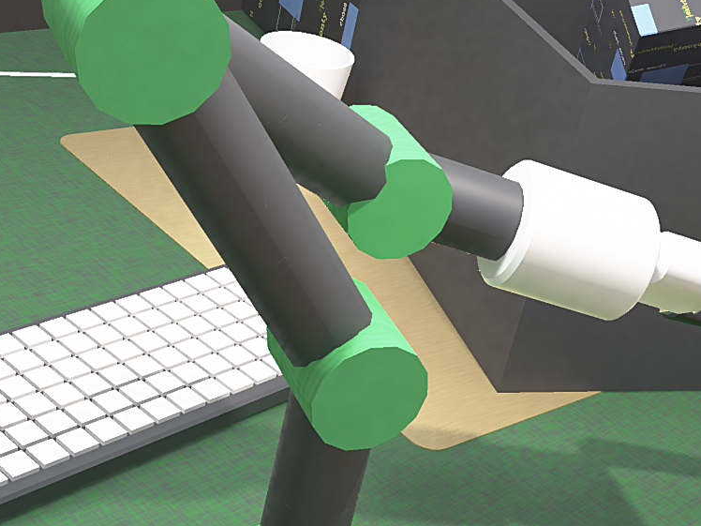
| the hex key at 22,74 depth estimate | 1.198 m |
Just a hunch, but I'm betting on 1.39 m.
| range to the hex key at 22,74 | 1.198 m |
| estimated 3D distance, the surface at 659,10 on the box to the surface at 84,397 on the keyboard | 0.442 m |
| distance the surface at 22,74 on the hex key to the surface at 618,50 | 0.522 m |
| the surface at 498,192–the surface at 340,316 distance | 0.136 m |
